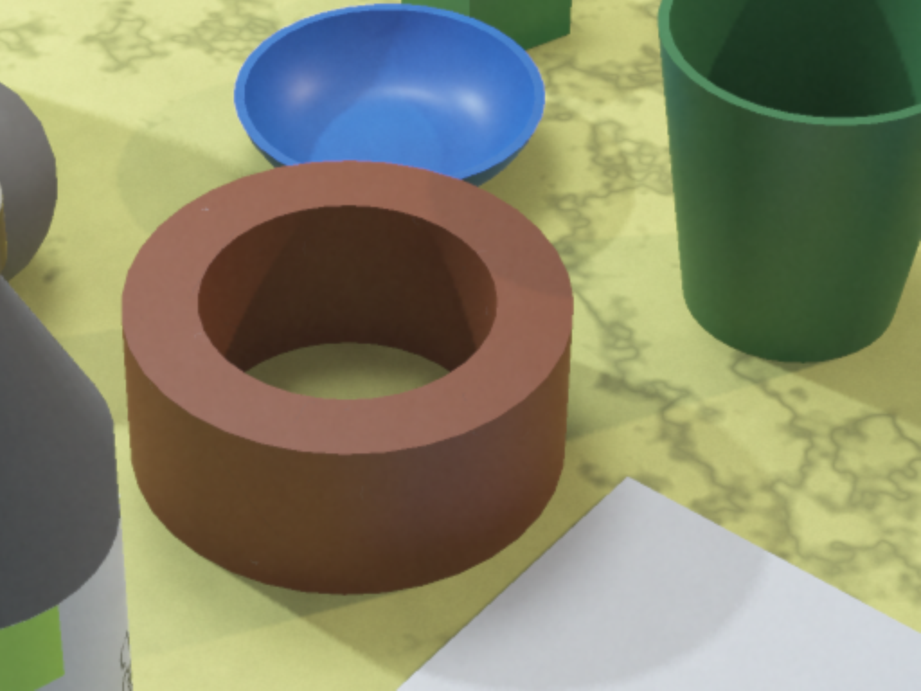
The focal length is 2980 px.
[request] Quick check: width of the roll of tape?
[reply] 4.3 inches
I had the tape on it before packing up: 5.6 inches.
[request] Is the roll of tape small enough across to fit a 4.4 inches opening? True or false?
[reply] false
